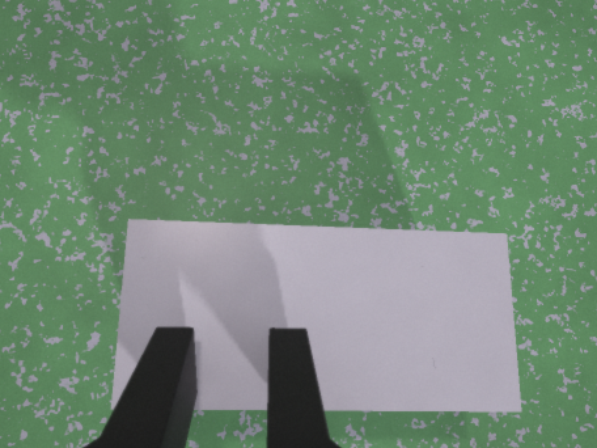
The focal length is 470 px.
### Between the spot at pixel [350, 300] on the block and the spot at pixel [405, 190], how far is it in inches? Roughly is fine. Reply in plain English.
About 3 inches.

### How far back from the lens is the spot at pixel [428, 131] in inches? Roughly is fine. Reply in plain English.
Approximately 9 inches.

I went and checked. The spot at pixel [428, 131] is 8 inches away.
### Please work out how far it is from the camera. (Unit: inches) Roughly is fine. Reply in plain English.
You said it's 8 inches.

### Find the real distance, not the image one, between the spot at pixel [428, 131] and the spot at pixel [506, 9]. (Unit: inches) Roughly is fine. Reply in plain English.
It comes to 3 inches.

